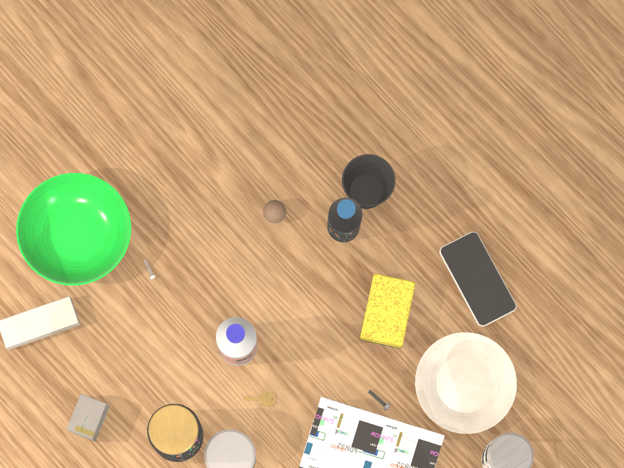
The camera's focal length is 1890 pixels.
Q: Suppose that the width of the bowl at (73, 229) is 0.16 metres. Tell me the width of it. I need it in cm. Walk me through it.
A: True span = 16.0 cm (your figure)
So the width is 16.0 cm.
